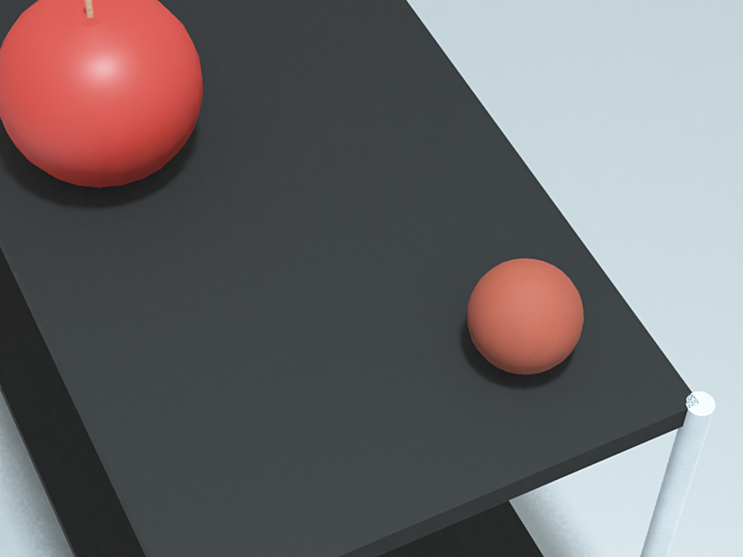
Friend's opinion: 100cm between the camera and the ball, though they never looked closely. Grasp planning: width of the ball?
3.9cm
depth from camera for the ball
58.5cm
